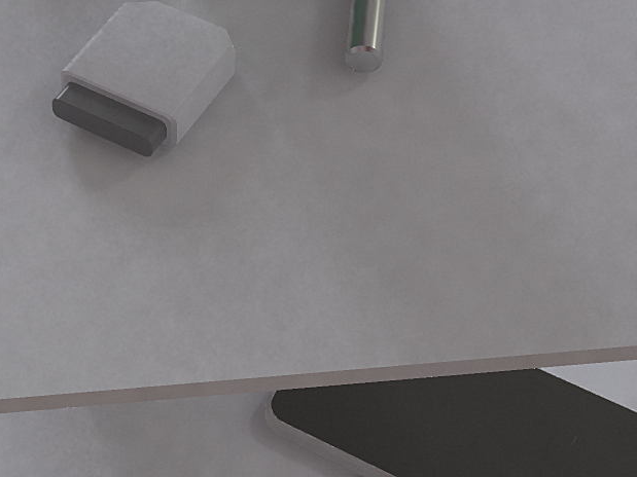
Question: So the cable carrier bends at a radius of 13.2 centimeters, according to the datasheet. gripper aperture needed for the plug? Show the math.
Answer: Depth ~ 41.4 cm
Edge pixels: (95, 35), (197, 118)
Size in the image = sqrt((197 - 95)**2 + (118 - 35)**2) = 132 px
Focal length ~ 1710 px
Actual size = depth * size in the image / focal length = 41.4 * 132 / 1710 = 3.2 cm
